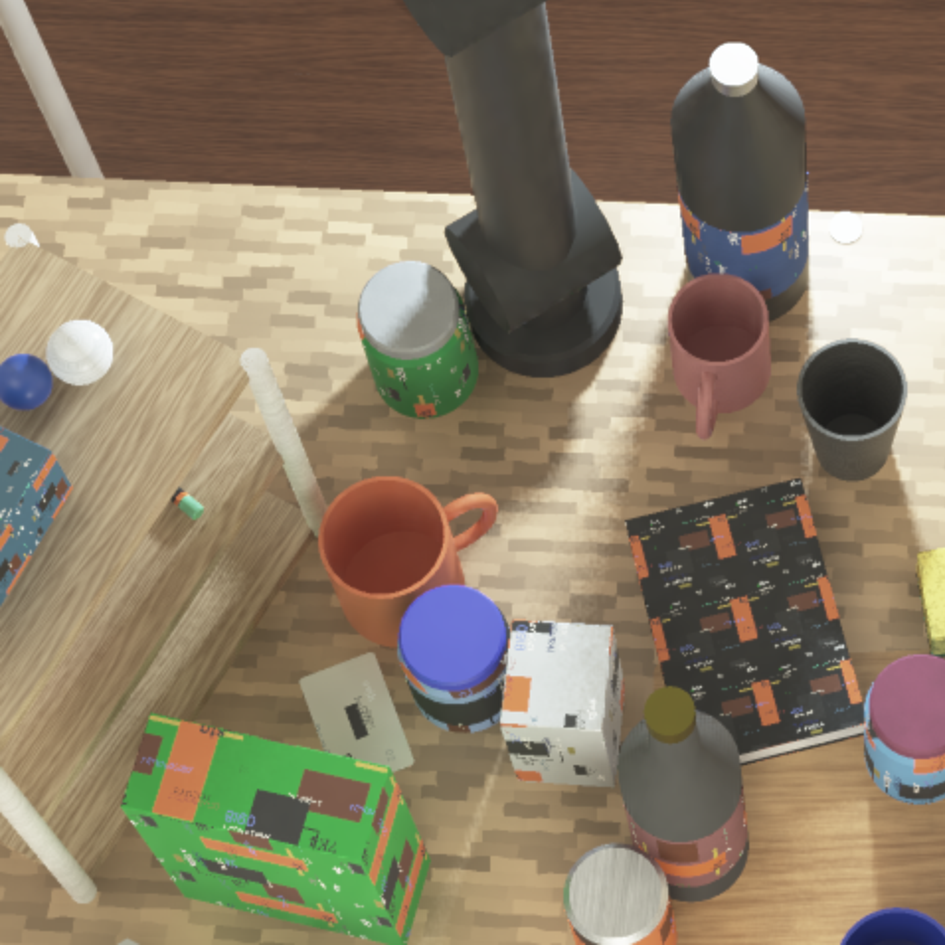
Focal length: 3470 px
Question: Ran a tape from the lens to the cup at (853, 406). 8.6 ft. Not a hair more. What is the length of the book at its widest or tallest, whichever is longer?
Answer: 0.7 ft.

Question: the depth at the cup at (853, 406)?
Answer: 8.6 ft.

